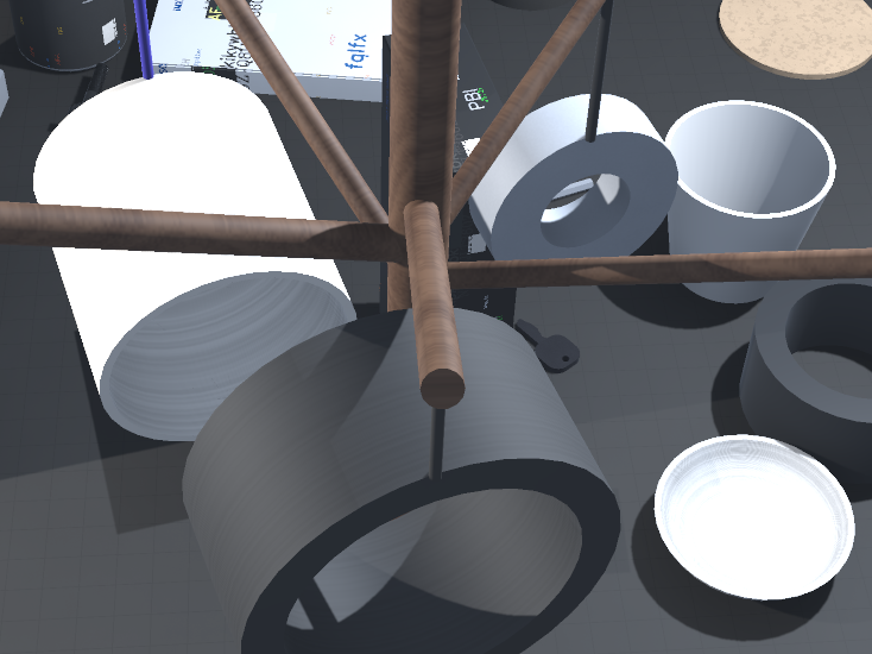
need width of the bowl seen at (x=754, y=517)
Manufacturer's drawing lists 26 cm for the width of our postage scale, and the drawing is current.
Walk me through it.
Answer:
Distance from the camera ≈ 82.8 cm
Endpoints: (656, 517), (853, 517)
Span in the image = 853 - 656 = 197 px
Focal length ≈ 1750 px
Real span = distance from the camera · span in the image / focal length = 82.8 · 197 / 1750 = 9.3 cm
